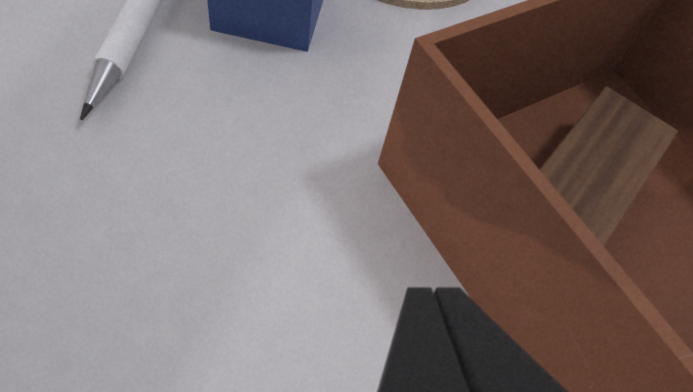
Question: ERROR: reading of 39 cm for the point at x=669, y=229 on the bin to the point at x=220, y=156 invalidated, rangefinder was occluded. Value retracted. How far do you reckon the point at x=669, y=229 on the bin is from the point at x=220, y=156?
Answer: 16.3 cm

